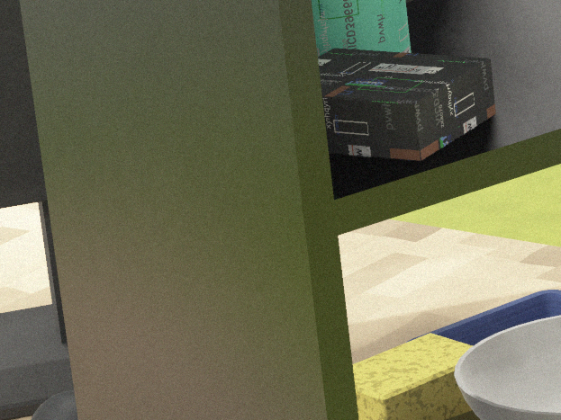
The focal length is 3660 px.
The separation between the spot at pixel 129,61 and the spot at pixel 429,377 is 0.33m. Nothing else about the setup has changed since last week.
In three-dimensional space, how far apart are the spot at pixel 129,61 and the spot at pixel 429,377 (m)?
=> 0.33m
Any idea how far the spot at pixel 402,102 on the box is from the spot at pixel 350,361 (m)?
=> Approximately 0.11m
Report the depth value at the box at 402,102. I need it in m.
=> Approximately 1.52m
